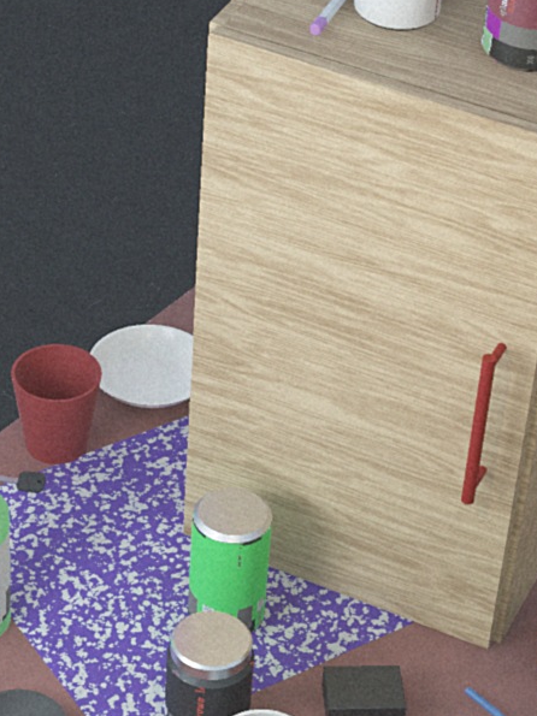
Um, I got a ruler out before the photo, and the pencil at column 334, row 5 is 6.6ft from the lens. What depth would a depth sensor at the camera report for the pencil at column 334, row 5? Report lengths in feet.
6.6ft
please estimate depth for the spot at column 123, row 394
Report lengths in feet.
About 8.2ft
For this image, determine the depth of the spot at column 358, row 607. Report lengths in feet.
About 7.5ft
